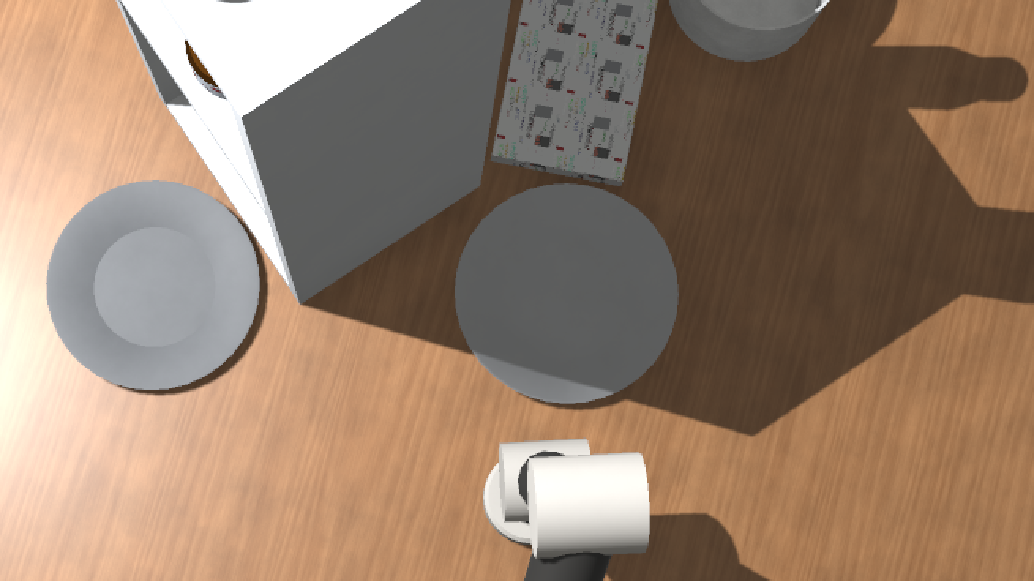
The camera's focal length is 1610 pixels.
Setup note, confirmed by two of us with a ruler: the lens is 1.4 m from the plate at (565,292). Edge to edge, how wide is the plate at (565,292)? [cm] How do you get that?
Depth ~ 140.0 cm, as given
Endpoints: (487, 214), (645, 372)
Size in pixels = sqrt((645 - 487)**2 + (372 - 214)**2) = 223 px
Real size = depth * size in pixels / focal length = 140.0 * 223 / 1610 = 19.4 cm
